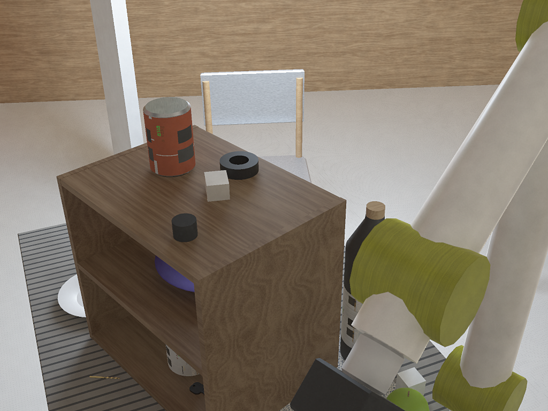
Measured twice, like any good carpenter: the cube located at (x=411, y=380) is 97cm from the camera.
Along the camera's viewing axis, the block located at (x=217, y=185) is 87cm out.
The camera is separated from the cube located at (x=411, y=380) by 97cm.
